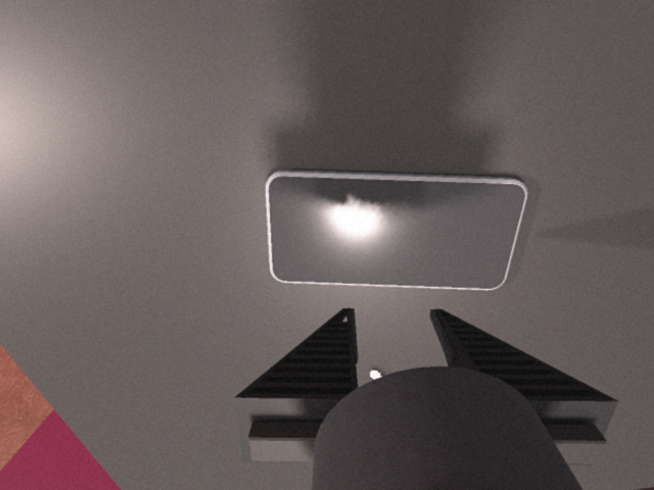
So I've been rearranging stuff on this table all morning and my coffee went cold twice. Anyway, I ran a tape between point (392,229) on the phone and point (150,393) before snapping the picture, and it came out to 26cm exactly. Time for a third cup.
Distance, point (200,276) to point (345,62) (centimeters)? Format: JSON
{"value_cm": 18}

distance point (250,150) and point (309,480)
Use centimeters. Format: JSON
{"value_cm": 33}

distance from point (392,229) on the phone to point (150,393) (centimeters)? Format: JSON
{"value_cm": 26}

